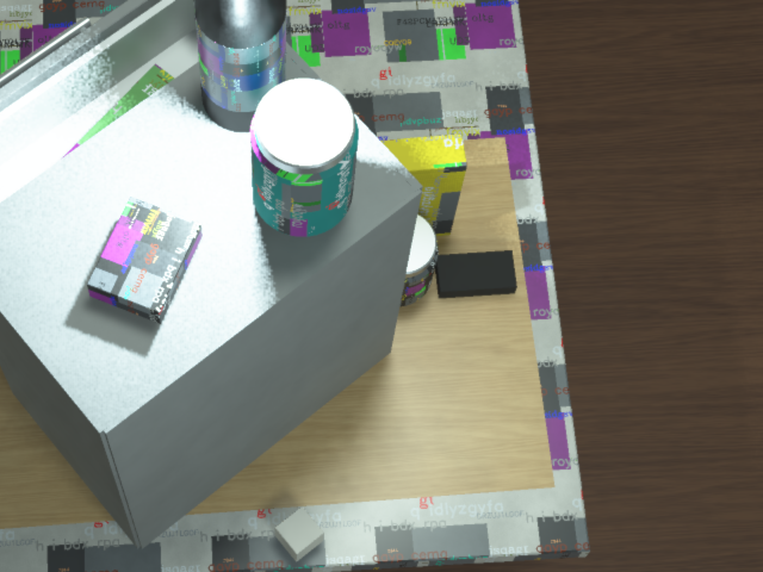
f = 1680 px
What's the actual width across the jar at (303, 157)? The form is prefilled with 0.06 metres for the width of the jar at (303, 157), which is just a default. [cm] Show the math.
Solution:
Distance from the camera ≈ 137.3 cm
Opposite edges: (252, 157), (355, 157)
Size in pixels = 355 - 252 = 103 px
Actual size = distance from the camera × size in pixels / focal length = 137.3 × 103 / 1680 = 8.4 cm
